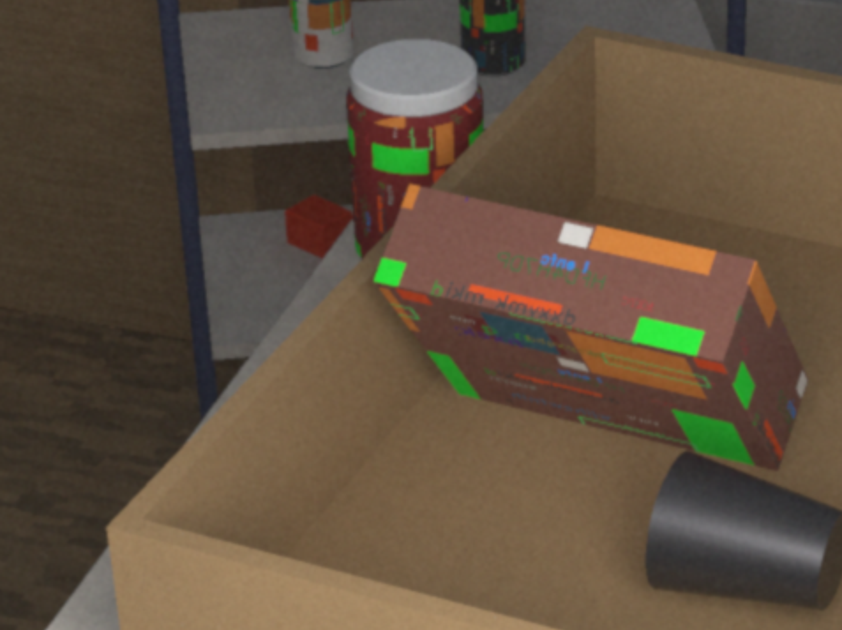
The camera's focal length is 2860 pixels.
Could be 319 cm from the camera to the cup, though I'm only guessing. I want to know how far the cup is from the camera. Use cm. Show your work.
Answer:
Physical size ≈ 6.4 cm
Edge pixels: (729, 597), (767, 483)
Size in the image = √((767 − 729)² + (597 − 483)²) = 120 px
Distance from the camera = focal length × physical size / size in the image = 2860 × 6.4 / 120 = 152.5 cm
